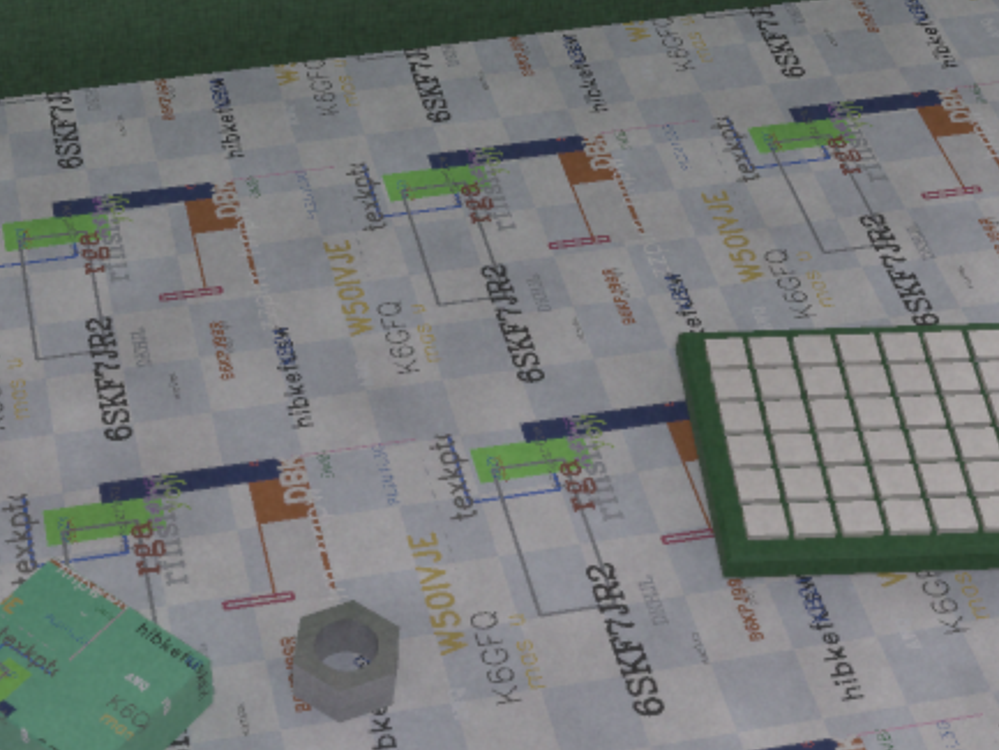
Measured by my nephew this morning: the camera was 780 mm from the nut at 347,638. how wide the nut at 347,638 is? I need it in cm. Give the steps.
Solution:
Distance from the camera ≈ 78.0 cm, as given
Edge pixels: (294, 661), (397, 661)
Span in pixels = 397 − 294 = 103 px
Focal length ≈ 2080 px
Real span = distance from the camera × span in pixels / focal length = 78.0 × 103 / 2080 = 3.9 cm
